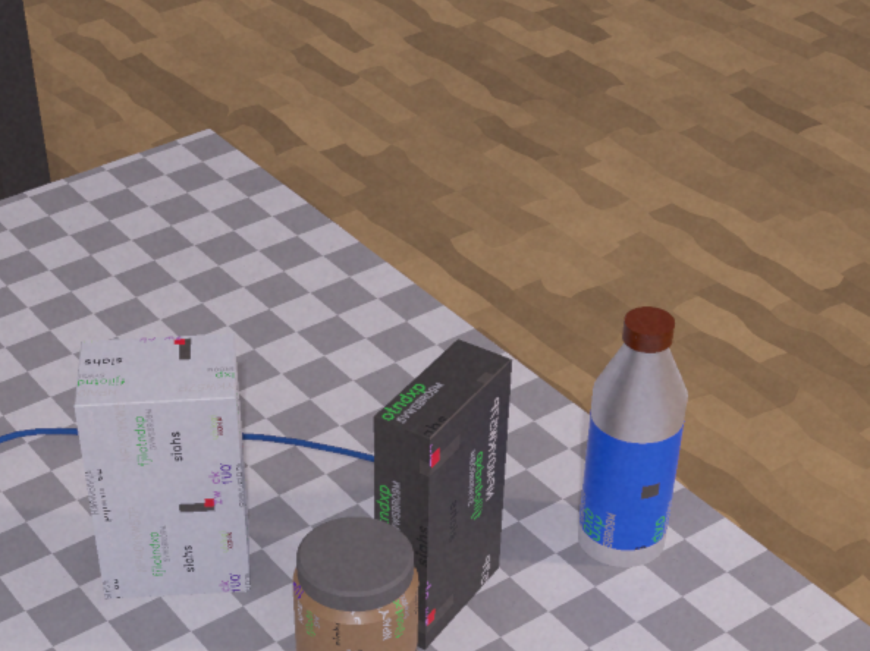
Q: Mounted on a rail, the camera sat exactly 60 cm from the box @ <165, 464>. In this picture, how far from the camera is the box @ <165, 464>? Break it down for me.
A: Depth ≈ 60.0 cm (as stated)
So the depth is 60.0 cm.
